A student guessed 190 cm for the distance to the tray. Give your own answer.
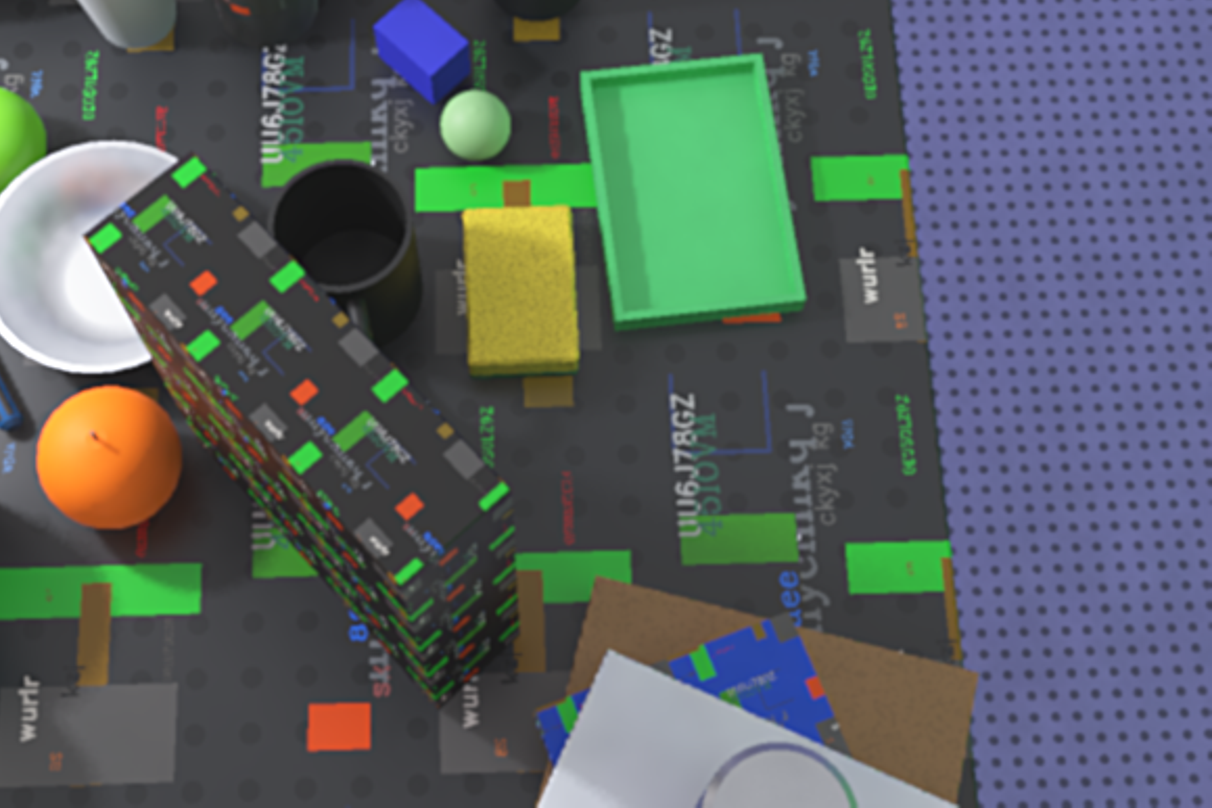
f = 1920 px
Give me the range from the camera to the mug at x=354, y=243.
109.9 cm
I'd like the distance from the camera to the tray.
111.2 cm
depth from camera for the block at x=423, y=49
110.8 cm
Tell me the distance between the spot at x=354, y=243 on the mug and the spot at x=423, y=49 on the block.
11.9 cm
